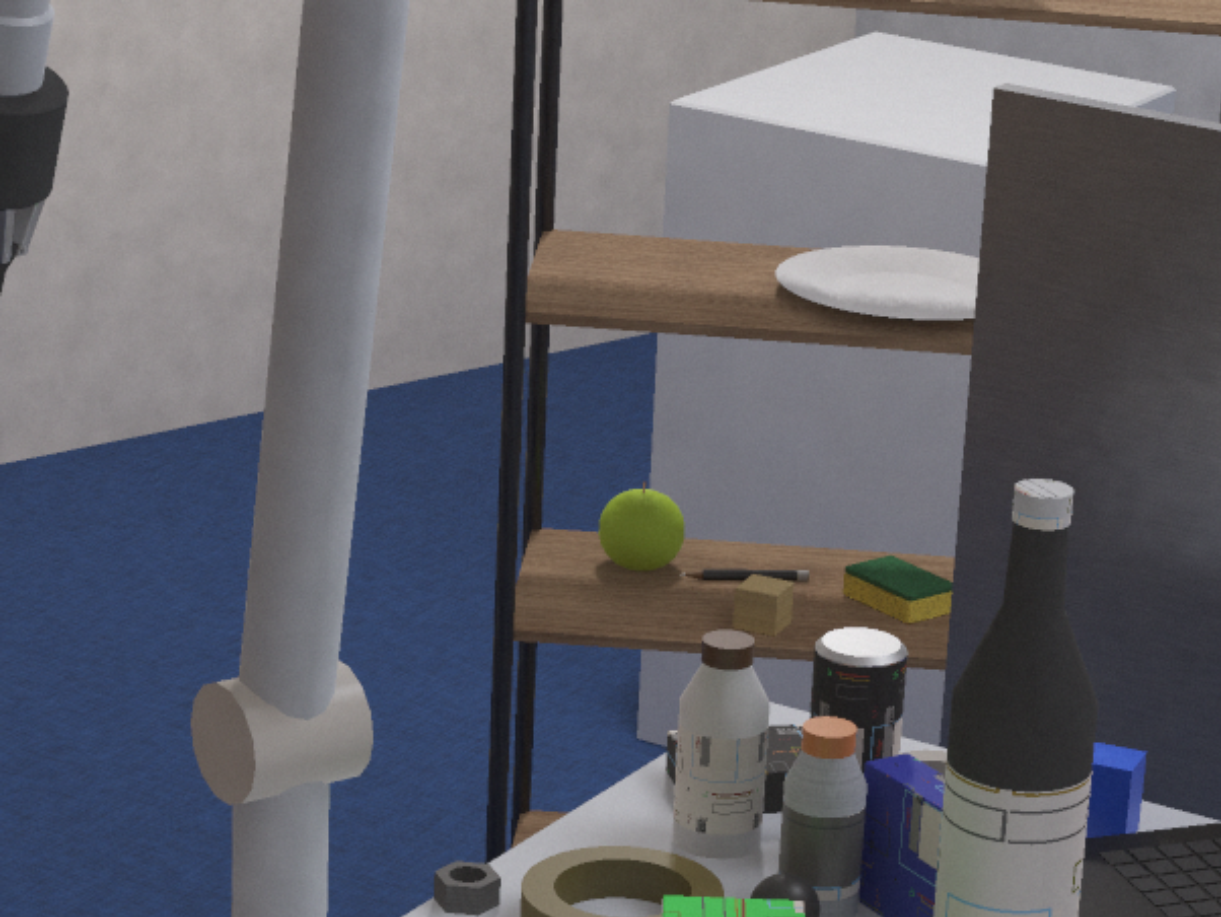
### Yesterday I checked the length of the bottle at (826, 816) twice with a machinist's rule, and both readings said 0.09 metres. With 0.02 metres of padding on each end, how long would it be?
0.13 metres.

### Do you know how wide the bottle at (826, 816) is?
0.04 metres.

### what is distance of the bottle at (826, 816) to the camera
1.9 metres.

